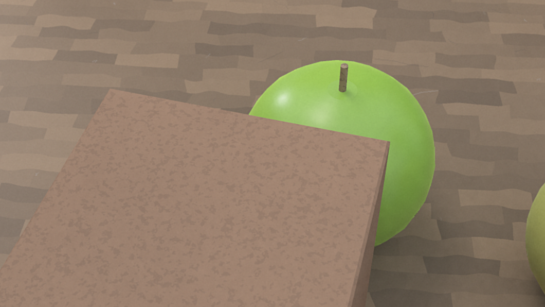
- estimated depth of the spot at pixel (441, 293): 28.6cm.
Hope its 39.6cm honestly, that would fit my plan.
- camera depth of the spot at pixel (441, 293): 28.6cm.
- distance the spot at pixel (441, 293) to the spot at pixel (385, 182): 5.5cm.
